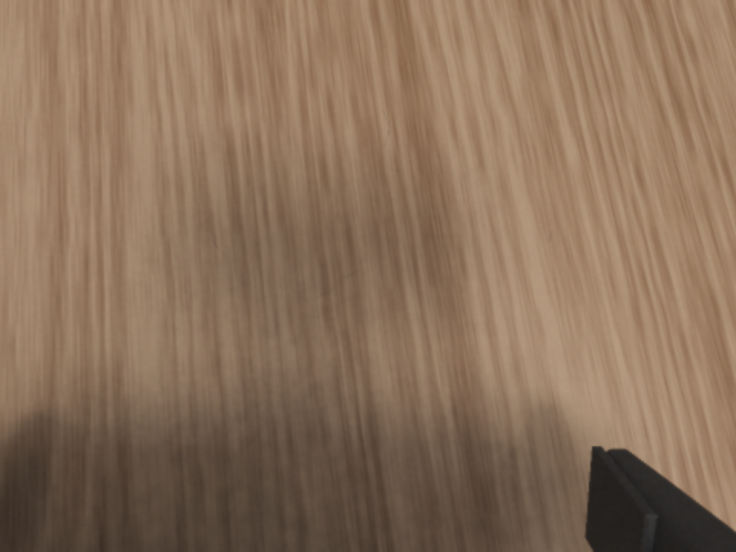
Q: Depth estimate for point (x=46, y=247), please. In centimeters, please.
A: I'd estimate 16 centimeters.
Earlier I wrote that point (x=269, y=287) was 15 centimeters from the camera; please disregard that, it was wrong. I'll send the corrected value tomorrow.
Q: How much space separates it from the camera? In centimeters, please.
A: Maybe 16 centimeters.
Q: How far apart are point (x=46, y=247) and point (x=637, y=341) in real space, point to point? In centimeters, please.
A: approx 14 centimeters
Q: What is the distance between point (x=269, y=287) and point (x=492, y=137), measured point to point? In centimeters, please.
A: Looks like 7 centimeters.
